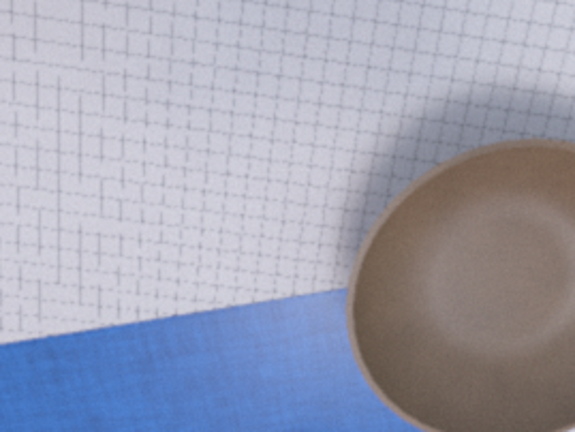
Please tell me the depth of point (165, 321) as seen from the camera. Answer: 298 millimeters
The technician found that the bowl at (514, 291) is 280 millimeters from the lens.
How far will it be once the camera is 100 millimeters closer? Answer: 180 millimeters
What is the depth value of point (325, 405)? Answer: 306 millimeters
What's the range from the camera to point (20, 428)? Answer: 315 millimeters
